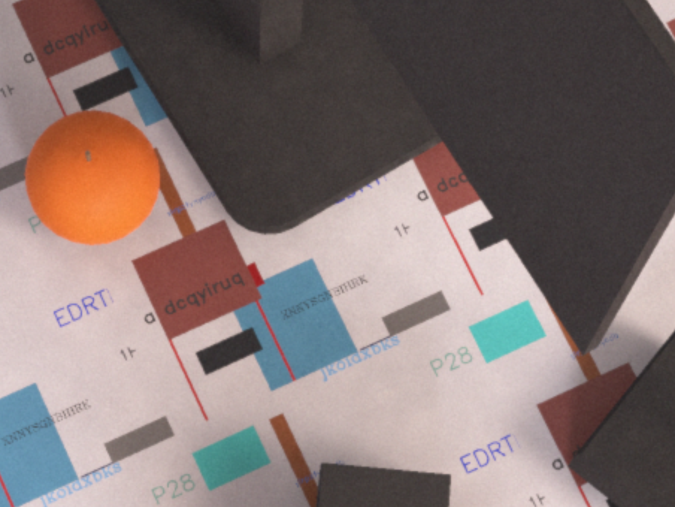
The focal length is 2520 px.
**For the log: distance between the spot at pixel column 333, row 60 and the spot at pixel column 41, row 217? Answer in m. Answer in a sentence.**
It's about 0.2 metres.

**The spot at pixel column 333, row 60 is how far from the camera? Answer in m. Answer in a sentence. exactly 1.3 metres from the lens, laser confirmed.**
It's 1.3 metres away.

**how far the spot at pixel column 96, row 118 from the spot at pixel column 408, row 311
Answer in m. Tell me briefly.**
Straight line: 0.2 metres.

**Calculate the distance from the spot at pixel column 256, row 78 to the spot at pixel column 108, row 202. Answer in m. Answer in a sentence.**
It comes to 0.1 metres.

